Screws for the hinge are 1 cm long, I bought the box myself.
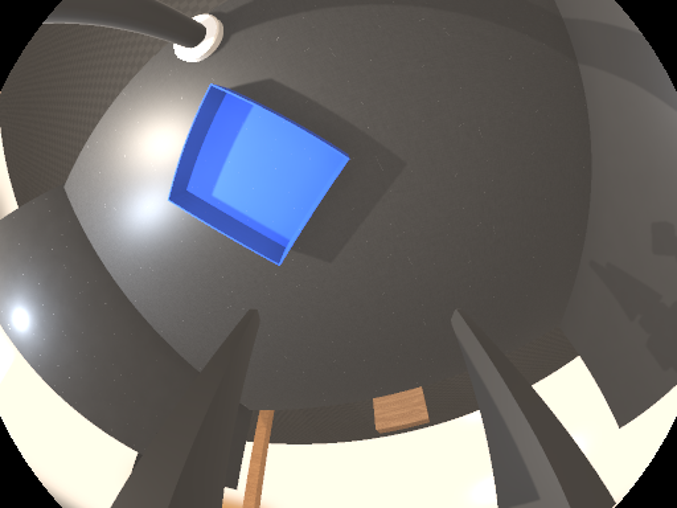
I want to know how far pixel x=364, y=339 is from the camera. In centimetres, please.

About 54.7 cm

